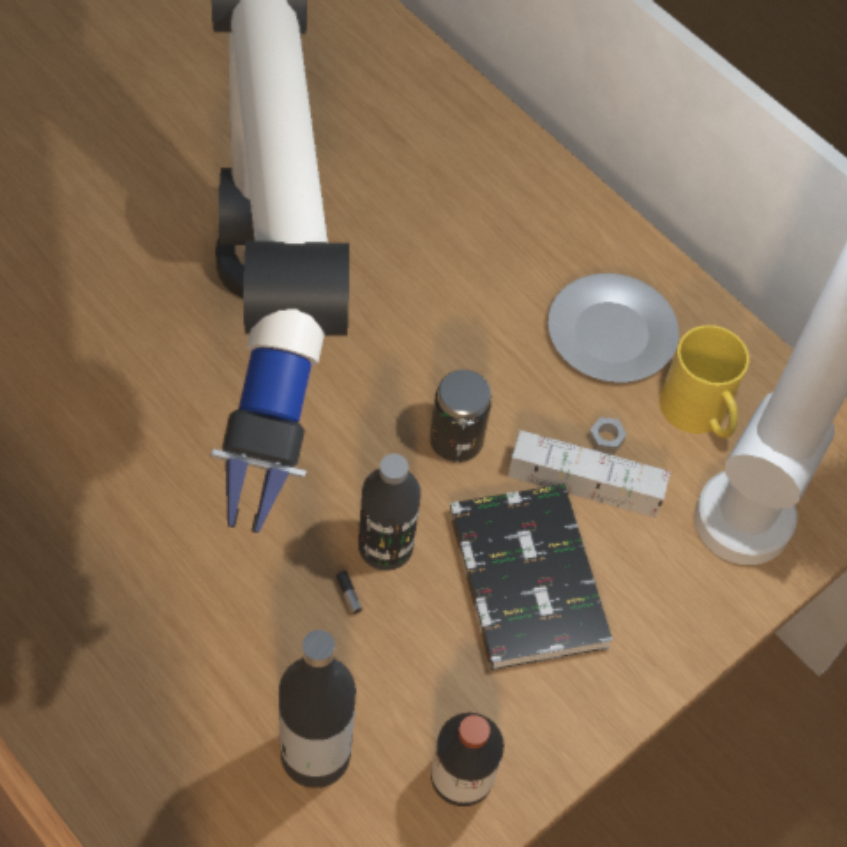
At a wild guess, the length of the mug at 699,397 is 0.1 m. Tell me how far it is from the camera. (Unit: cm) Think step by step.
Real size ≈ 13.1 cm
Endpoints: (693, 433), (714, 328)
Size in the image = √((714 − 693)² + (433 − 328)²) = 107 px
Focal length ≈ 1590 px
Depth = focal length × real size / size in the image = 1590 × 13.1 / 107 = 194.7 cm
